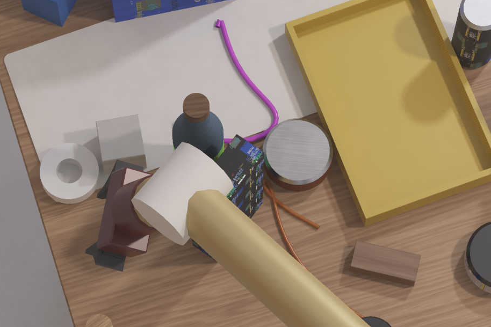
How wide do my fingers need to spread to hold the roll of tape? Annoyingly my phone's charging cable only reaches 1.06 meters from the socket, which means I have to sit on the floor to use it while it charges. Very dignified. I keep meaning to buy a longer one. About 0.07 meters
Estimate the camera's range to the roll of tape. About 2.68 meters
